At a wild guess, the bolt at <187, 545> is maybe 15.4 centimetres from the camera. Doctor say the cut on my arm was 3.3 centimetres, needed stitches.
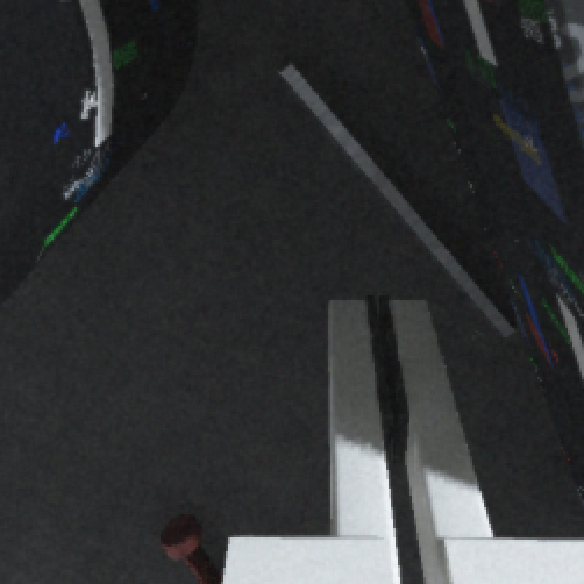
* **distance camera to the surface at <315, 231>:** 13.9 centimetres
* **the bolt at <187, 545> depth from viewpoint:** 17.6 centimetres
